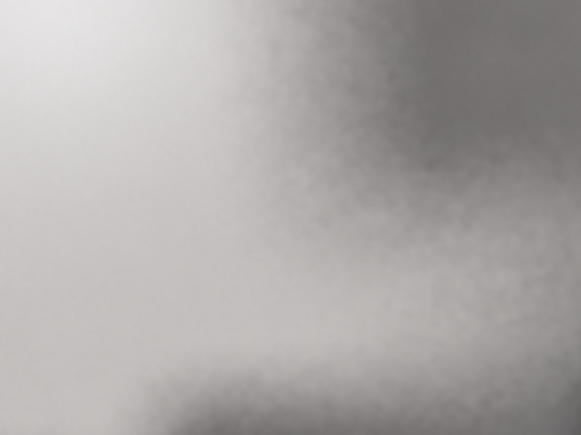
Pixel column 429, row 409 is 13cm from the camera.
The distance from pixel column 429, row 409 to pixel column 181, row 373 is 3.3cm.
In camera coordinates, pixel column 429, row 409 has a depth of 13cm.
